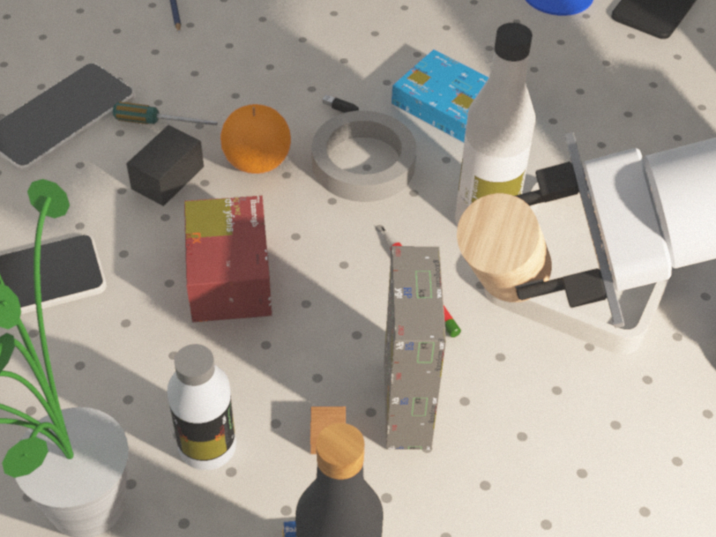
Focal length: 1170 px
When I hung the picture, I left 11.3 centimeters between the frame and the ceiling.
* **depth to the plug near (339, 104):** 123.1 centimeters
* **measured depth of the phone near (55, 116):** 121.5 centimeters
